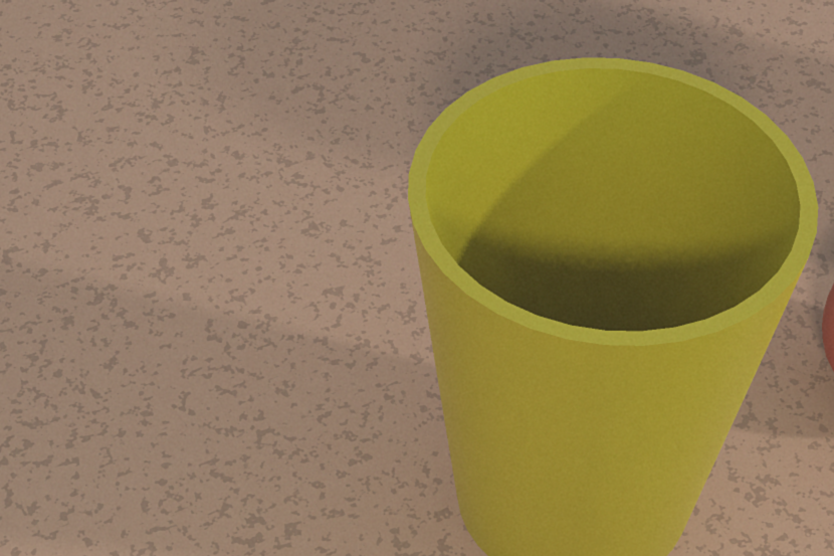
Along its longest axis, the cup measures 0.1 m.
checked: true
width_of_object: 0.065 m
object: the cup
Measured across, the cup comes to 0.065 m.
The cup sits 0.331 m from the camera.
